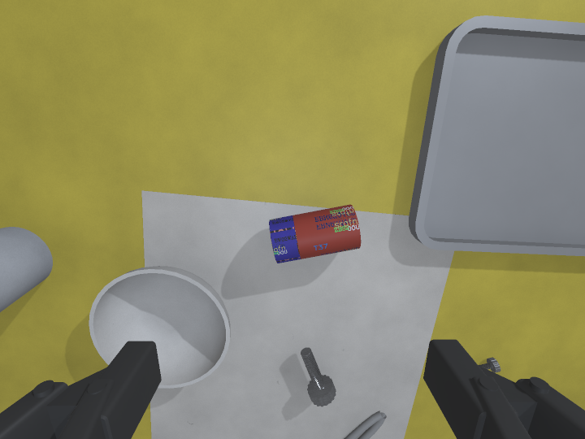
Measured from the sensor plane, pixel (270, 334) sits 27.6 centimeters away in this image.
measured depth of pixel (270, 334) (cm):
27.6
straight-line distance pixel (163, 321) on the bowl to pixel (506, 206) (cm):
32.6
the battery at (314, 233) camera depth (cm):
21.2
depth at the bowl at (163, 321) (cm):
26.4
